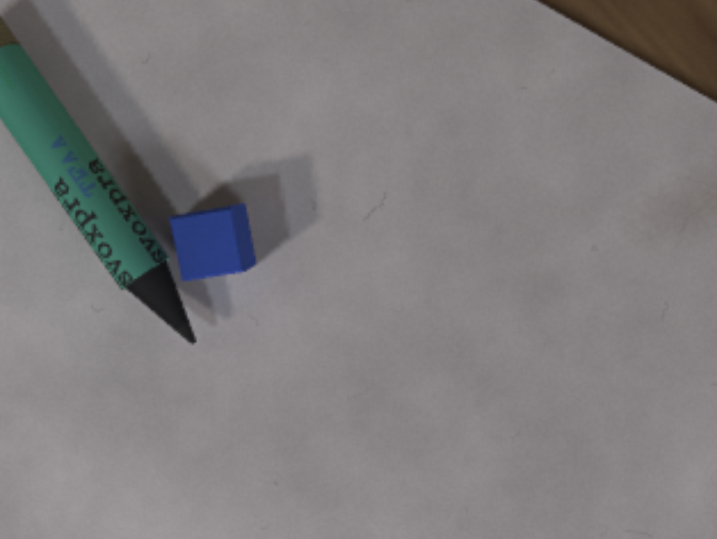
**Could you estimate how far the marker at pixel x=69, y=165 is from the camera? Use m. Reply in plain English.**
Roughly 0.245 meters from the viewpoint.

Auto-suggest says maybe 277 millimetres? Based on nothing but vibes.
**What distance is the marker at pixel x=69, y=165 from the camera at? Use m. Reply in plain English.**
0.245 meters from the camera.

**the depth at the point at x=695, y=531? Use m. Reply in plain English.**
Maybe 0.263 meters.

